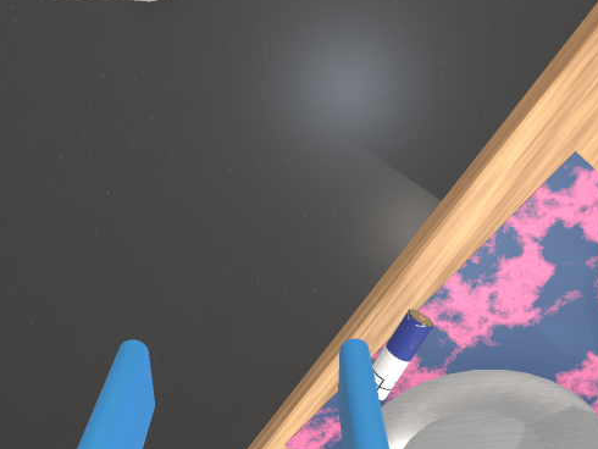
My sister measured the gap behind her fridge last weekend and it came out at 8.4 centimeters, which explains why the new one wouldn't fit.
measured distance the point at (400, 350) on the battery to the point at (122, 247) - 103.5 centimeters
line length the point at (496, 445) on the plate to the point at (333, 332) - 95.7 centimeters
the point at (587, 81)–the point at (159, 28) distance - 97.7 centimeters
